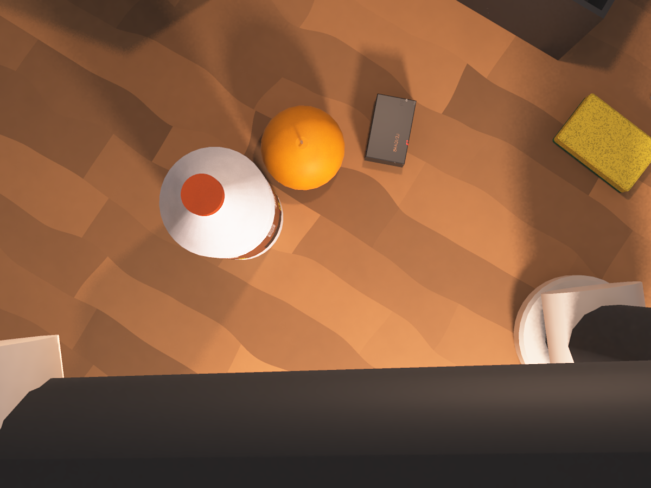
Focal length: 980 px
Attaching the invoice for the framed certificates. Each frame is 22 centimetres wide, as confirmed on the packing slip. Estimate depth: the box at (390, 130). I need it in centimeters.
98.5 centimetres
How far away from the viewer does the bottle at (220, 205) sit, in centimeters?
71.1 centimetres
